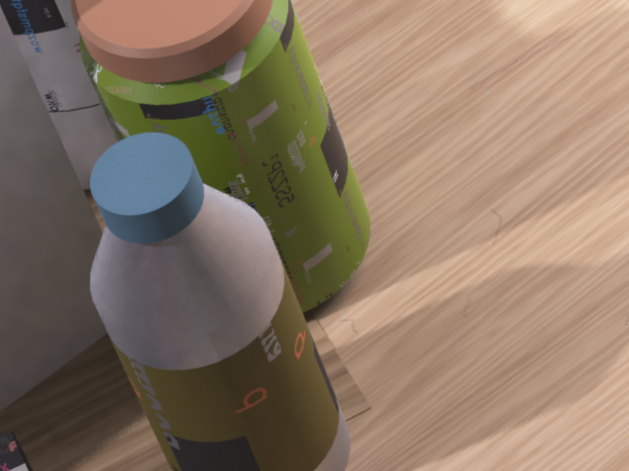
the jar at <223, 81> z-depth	1.145m.
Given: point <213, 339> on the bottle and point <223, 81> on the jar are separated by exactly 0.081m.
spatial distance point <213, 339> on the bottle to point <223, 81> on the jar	0.081m.
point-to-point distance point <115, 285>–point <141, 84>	0.068m.
